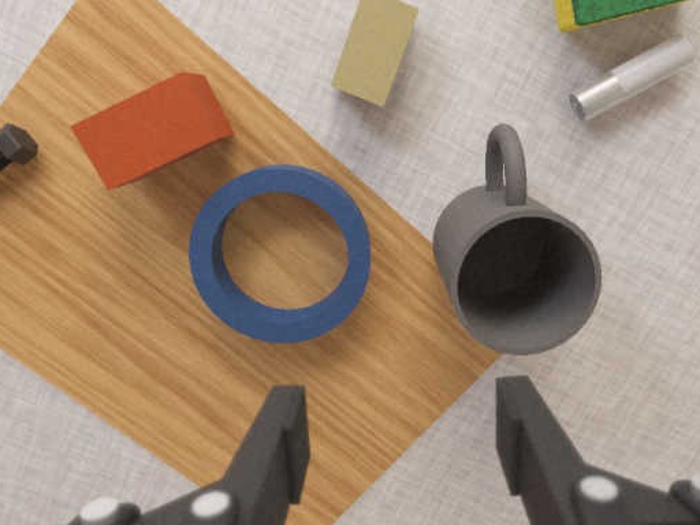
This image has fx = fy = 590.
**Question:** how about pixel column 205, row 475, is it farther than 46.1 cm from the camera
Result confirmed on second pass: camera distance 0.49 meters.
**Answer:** Yes.

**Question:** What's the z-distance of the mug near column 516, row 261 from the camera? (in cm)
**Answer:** 42.9 cm.

